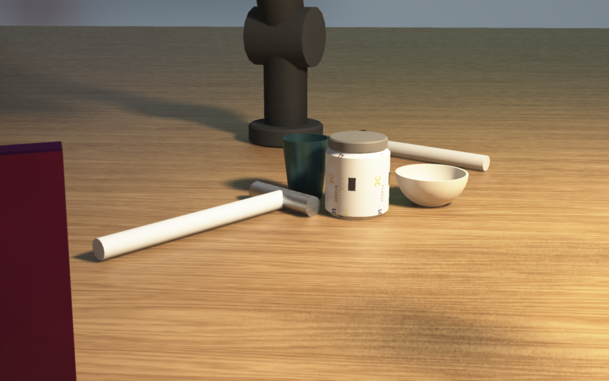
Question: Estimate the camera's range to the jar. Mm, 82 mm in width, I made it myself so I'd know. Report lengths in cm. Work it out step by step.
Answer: Physical size = 8.2 cm, as given
Edges: (325, 174), (389, 176)
Size in the image = sqrt((389 - 325)^2 + (176 - 174)^2) = 64 px
Focal length: about 740 px
Depth = focal length * physical size / size in the image = 740 * 8.2 / 64 = 94.8 cm
